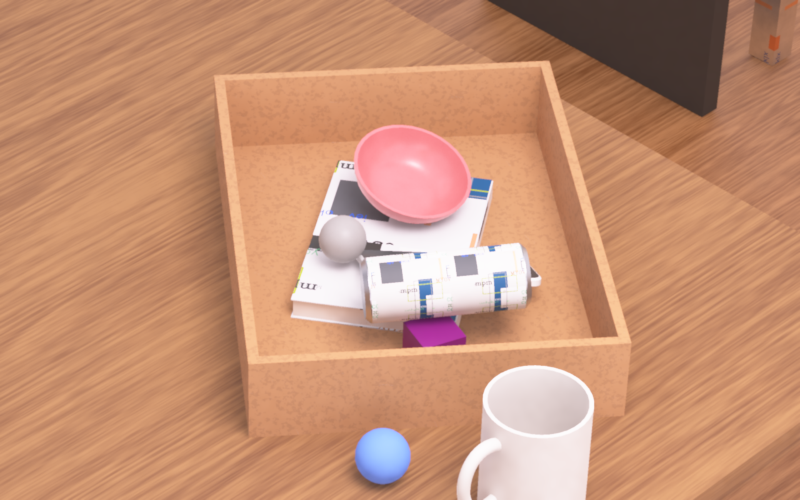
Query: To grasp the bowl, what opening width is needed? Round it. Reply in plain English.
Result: 0.1 metres
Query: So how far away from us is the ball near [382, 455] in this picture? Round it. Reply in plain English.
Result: Its depth is about 2.1 metres.
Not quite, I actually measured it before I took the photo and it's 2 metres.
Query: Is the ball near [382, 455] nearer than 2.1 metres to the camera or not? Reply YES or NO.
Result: YES
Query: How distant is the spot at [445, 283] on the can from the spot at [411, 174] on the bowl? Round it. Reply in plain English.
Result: Straight line: 0.2 metres.
